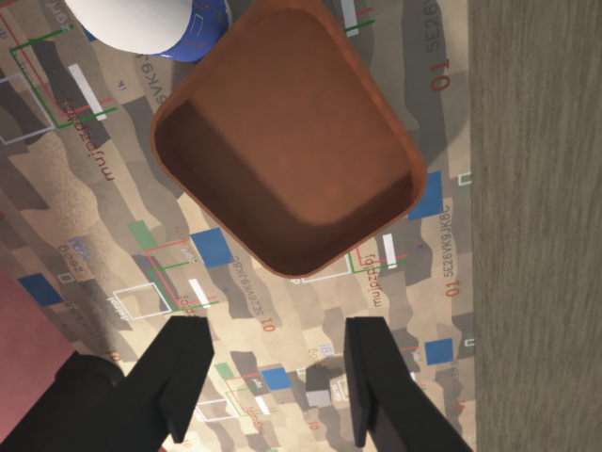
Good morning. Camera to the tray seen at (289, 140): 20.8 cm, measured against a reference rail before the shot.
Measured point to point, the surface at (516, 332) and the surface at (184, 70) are 135.3 cm apart.
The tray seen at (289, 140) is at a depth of 20.8 cm.
